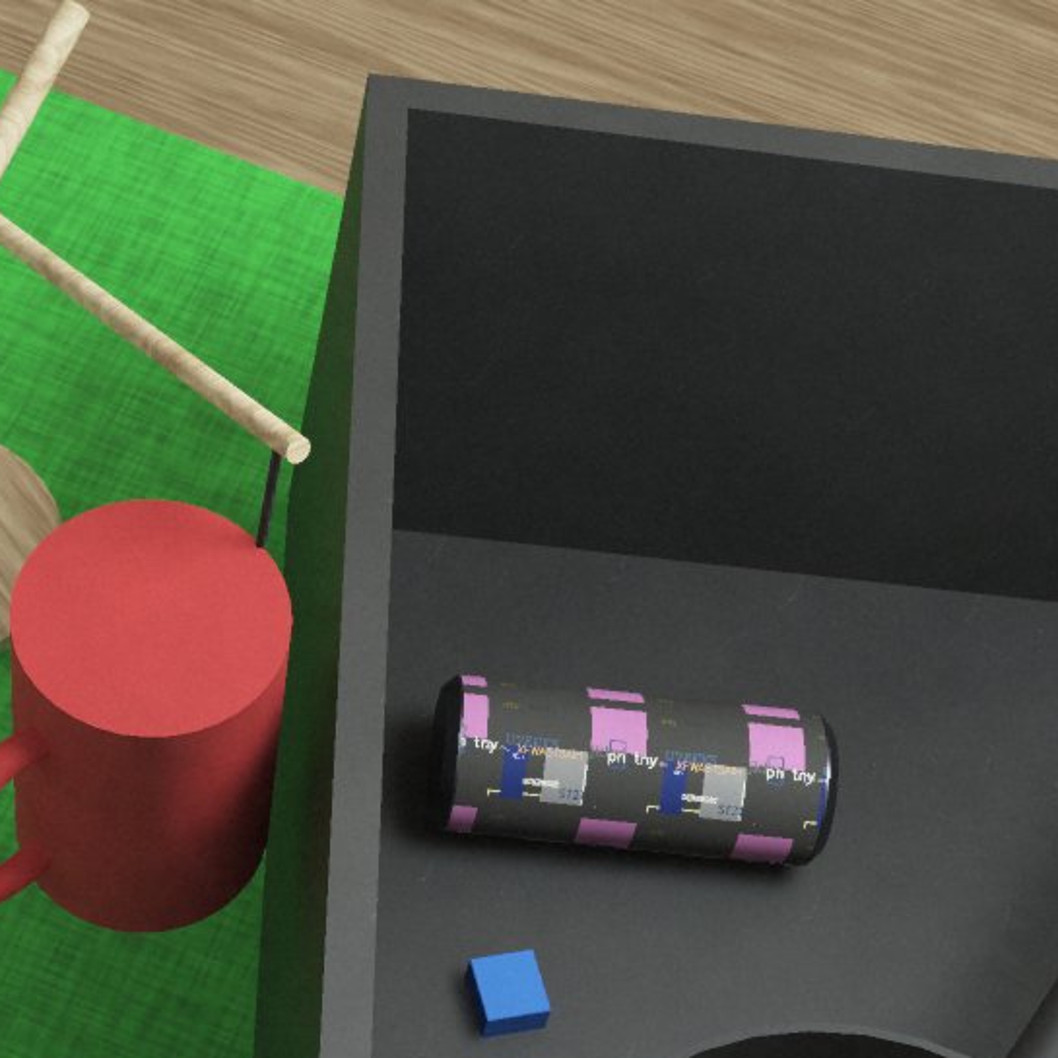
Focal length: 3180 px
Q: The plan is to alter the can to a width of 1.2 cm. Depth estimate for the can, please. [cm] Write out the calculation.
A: Physical span ≈ 5.2 cm
Opposite edges: (625, 847), (640, 694)
Span in pixels = √((640 − 625)² + (847 − 694)²) = 154 px
Distance = focal length × physical span ÷ span in pixels = 3180 × 5.2 ÷ 154 = 107.4 cm
